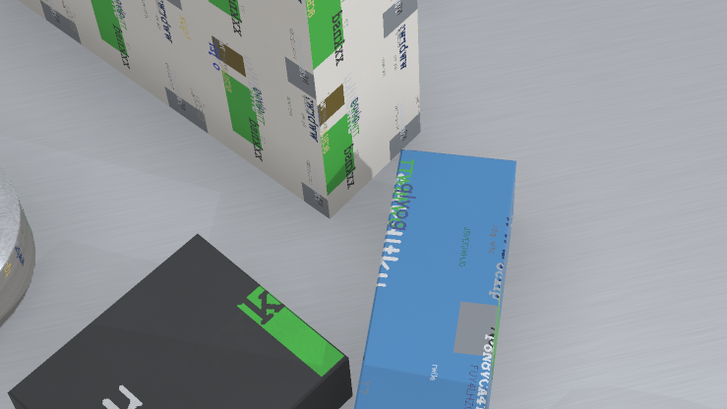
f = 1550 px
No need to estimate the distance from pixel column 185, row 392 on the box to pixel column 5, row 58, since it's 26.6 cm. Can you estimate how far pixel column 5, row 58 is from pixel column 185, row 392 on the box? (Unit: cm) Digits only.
26.6
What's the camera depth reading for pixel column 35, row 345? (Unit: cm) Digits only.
76.5
